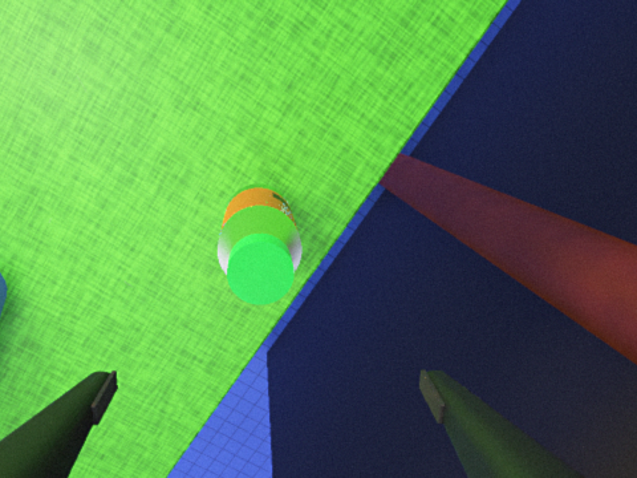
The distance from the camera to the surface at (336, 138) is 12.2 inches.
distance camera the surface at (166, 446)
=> 14.3 inches from the camera.
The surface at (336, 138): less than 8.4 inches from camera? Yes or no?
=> no
